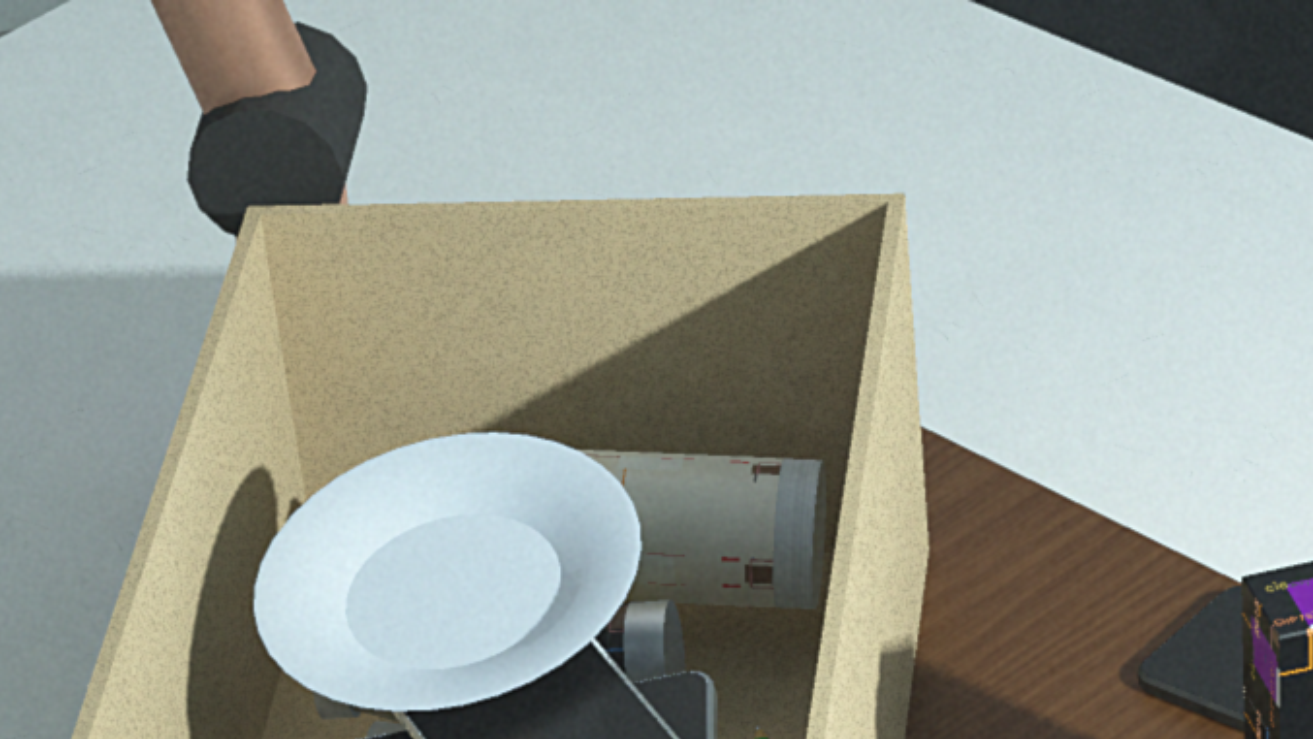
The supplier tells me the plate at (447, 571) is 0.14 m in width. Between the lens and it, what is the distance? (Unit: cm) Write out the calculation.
Real span = 14.0 cm (from the question)
Edge pixels: (259, 625), (637, 517)
Span in the image = √((637 - 259)² + (625 - 517)²) = 393 px
Focal length ≈ 5010 px
Depth = focal length × real span / span in the image = 5010 × 14.0 / 393 = 178.5 cm
